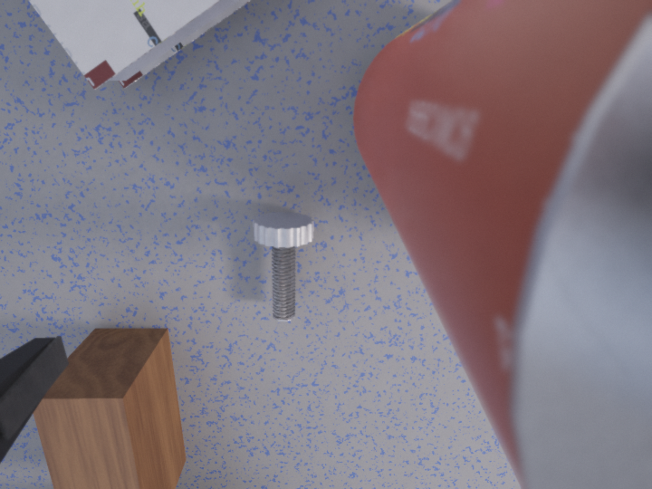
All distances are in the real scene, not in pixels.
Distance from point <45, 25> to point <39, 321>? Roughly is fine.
As the crow flies, point <39, 321> to point <45, 25> is 10 centimeters.
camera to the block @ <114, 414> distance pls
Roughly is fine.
The depth of the block @ <114, 414> is 13 centimeters.
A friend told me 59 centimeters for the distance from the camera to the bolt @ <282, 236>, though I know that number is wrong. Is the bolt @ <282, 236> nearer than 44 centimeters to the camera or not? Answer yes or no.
yes
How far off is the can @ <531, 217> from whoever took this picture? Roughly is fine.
The can @ <531, 217> sits 2 centimeters from the camera.
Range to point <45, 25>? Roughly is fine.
The camera is separated from point <45, 25> by 13 centimeters.
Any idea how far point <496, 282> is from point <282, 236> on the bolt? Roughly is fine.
As the crow flies, point <282, 236> on the bolt to point <496, 282> is 12 centimeters.
